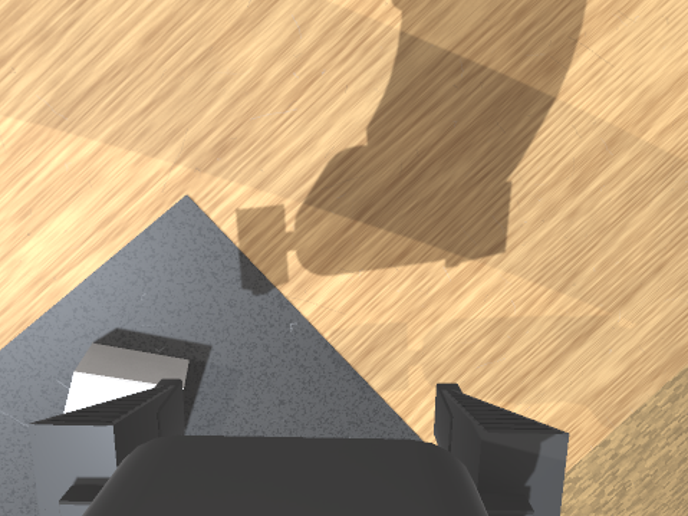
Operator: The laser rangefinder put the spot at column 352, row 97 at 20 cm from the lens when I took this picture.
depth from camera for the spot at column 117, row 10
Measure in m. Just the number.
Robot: 0.164
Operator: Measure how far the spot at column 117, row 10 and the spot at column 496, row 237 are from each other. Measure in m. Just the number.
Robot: 0.226
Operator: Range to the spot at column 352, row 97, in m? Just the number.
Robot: 0.2
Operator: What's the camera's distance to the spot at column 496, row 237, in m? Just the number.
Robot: 0.248
